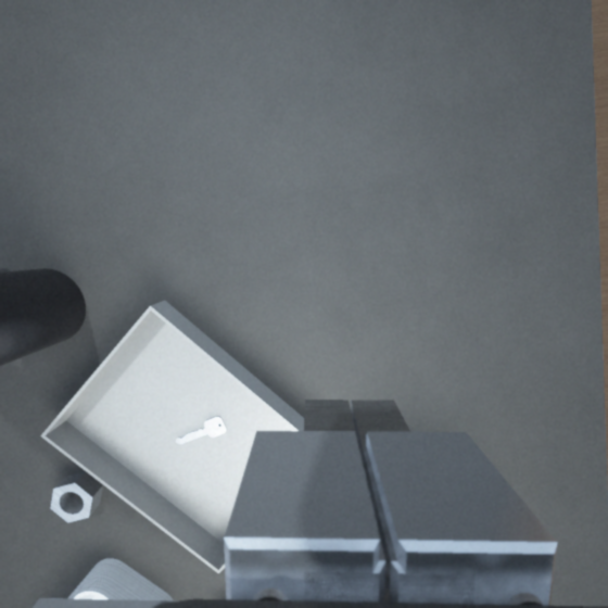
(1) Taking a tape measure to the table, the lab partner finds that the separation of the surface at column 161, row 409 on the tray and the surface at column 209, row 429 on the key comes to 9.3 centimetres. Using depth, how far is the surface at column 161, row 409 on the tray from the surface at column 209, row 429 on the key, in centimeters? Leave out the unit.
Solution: 9.3
